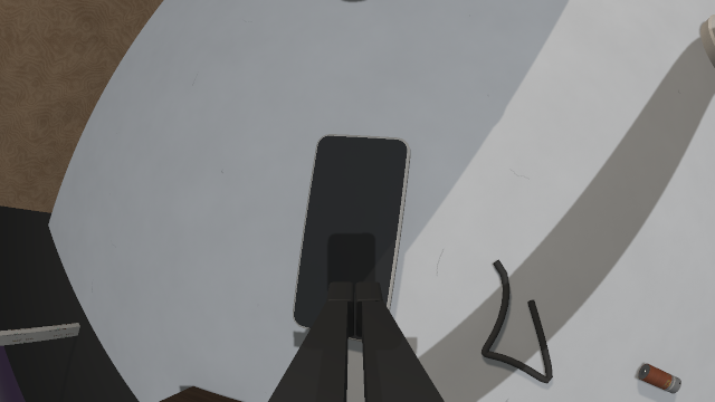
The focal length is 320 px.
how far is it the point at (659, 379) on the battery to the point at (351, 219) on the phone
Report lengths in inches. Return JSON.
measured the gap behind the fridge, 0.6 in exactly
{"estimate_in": 11.4}
